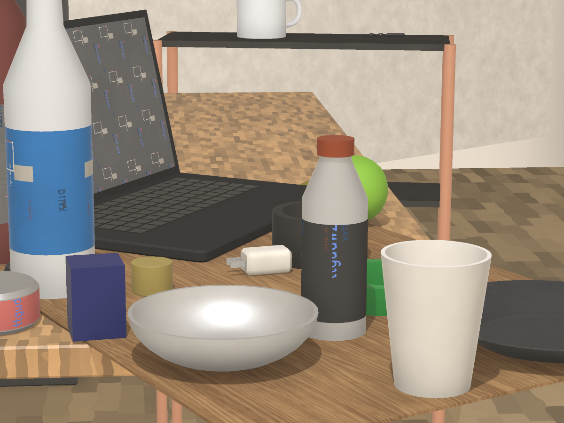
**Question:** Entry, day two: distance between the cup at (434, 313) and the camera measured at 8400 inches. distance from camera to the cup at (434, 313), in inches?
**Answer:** Roughly 39 inches. The 8400 inches figure must have the wrong number or unit.

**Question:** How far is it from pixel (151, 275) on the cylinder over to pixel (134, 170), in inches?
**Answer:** About 16.8 inches.

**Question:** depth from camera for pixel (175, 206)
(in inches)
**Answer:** About 61.6 inches.

